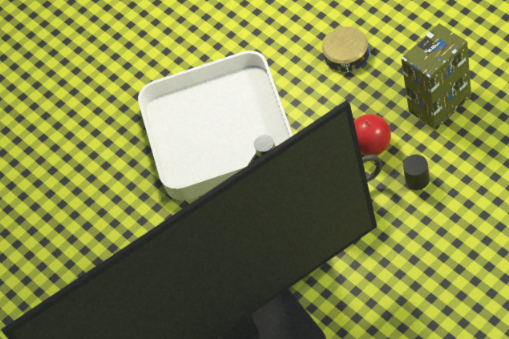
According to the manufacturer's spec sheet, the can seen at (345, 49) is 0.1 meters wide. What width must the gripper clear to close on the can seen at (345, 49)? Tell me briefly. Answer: The can seen at (345, 49) measures 0.1 meters across.
